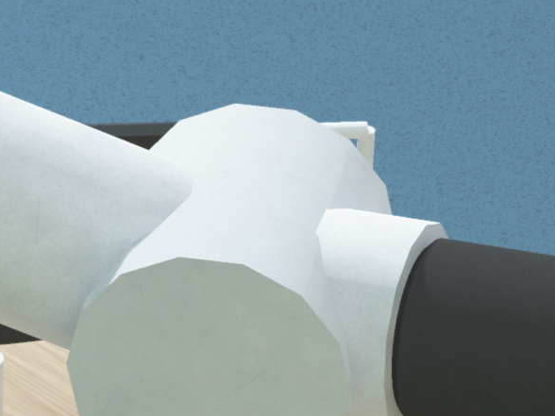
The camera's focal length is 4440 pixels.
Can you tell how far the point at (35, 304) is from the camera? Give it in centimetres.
about 156 cm
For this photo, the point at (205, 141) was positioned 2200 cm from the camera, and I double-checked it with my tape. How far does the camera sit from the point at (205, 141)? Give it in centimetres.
That 2200 cm doesn't fit this picture. I'd estimate 160 cm.
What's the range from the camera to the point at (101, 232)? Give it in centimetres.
about 155 cm
